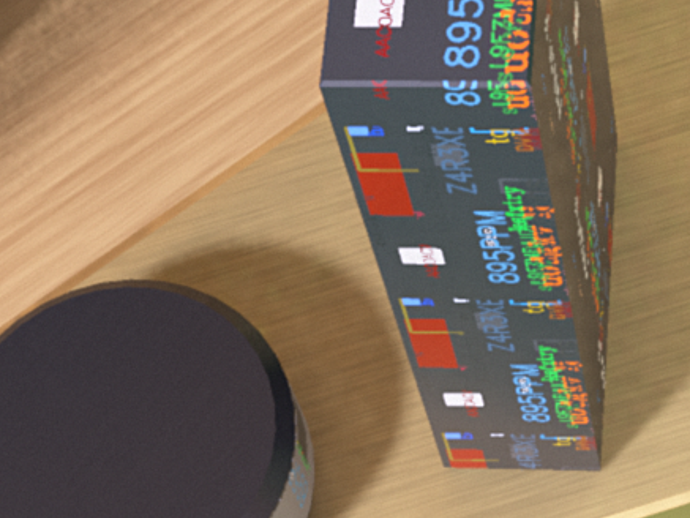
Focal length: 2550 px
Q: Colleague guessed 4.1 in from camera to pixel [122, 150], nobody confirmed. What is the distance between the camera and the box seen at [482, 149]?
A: 18.6 in.
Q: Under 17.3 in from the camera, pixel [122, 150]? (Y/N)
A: N.
